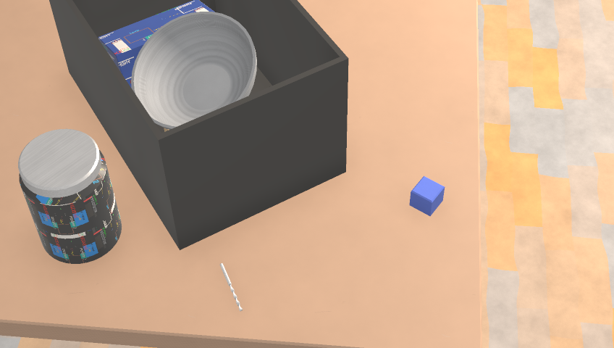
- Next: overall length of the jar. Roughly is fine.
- 5 in
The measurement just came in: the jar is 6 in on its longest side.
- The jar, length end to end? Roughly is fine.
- 6 in
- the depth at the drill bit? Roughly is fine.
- 44 in
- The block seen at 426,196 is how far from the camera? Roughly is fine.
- 45 in
